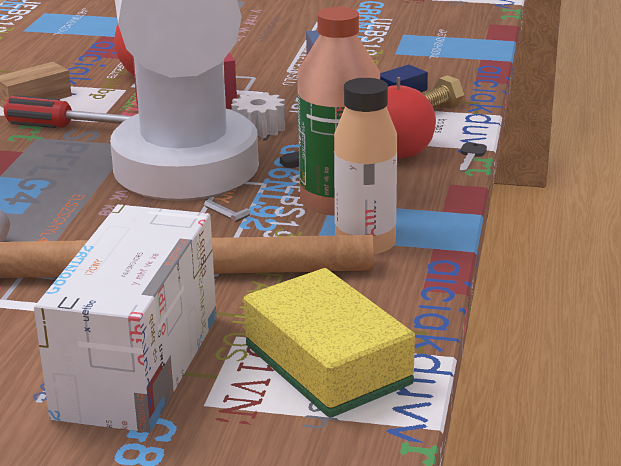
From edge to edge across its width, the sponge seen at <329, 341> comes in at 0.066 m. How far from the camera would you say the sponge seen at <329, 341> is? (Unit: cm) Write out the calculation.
Real size = 6.6 cm (as stated)
Edges: (290, 383), (365, 297)
Size in pixels = √((365 − 290)² + (383 − 297)²) = 114 px
Focal length ≈ 1290 px
Distance from the camera = focal length × real size ÷ size in pixels = 1290 × 6.6 ÷ 114 = 74.7 cm
